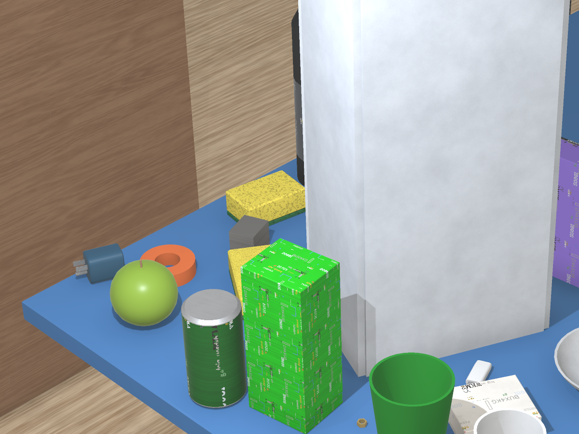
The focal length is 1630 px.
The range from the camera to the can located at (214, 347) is 1.8 metres.
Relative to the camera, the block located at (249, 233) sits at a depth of 2.1 metres.
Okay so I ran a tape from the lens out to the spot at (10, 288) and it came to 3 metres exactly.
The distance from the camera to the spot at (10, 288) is 3 metres.
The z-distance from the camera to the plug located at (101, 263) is 1.9 metres.
